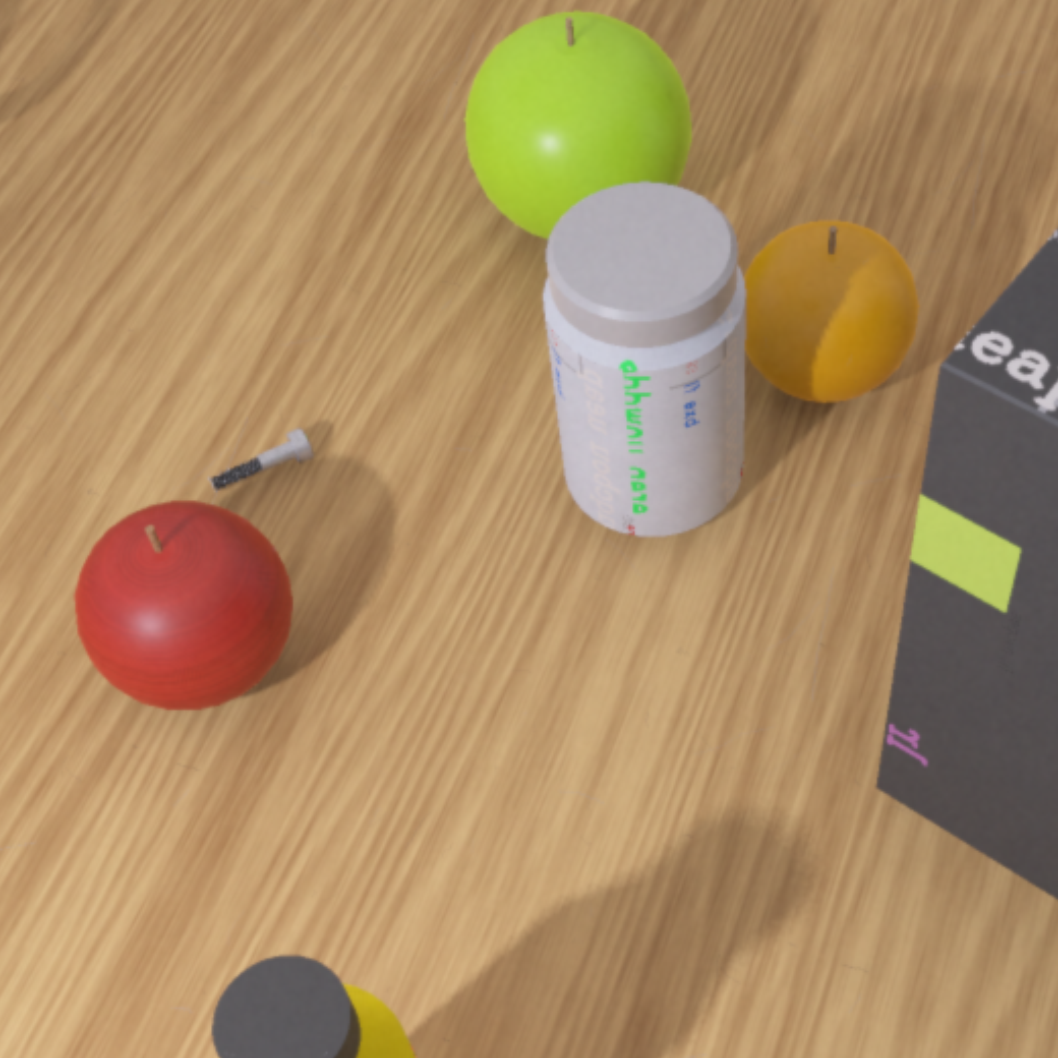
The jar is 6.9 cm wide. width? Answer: 6.9 cm
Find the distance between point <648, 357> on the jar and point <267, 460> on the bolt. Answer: approx. 19.2 cm
